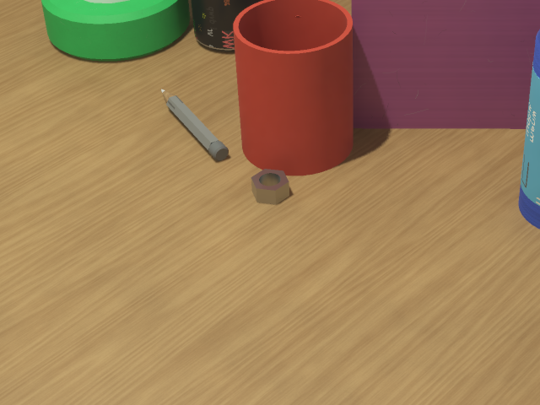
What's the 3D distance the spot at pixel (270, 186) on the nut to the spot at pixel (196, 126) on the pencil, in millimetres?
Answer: Close to 79 millimetres.
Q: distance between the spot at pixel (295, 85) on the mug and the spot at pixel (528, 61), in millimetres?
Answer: Roughly 142 millimetres in a straight line.
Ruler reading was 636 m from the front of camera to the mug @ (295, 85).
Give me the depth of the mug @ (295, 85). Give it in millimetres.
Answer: It looks closer to 636 millimetres, so I'd double-check that 636 m.
